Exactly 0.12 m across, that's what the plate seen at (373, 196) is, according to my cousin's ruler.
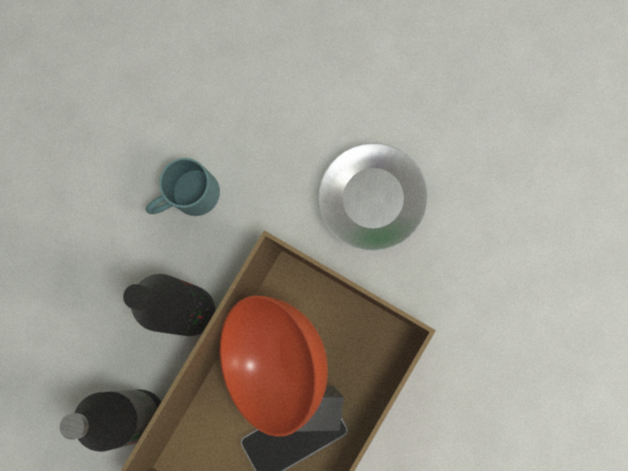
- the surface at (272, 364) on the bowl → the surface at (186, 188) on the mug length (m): 0.24
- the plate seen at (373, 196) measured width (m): 0.12
